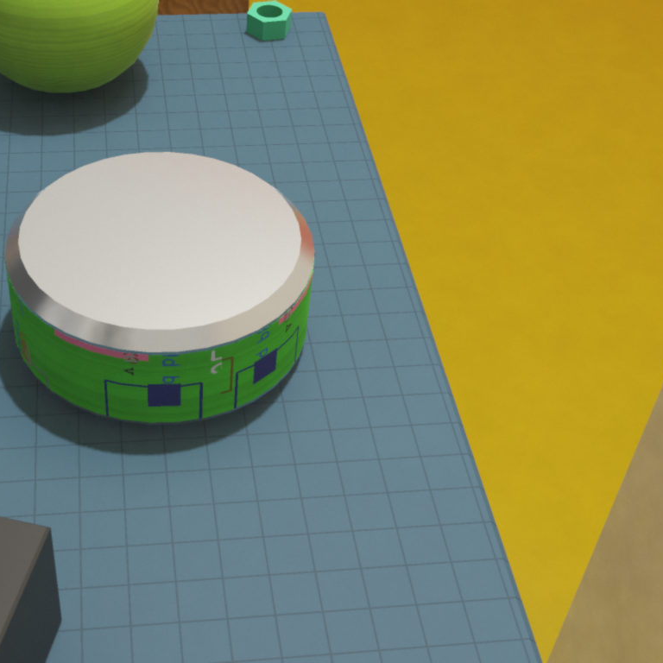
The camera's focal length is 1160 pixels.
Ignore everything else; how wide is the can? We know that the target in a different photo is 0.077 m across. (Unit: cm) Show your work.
Depth ~ 30.7 cm
Opposite edges: (9, 288), (310, 288)
Apparent span = 310 - 9 = 301 px
Real span = depth * apparent span / focal length = 30.7 * 301 / 1160 = 8.0 cm
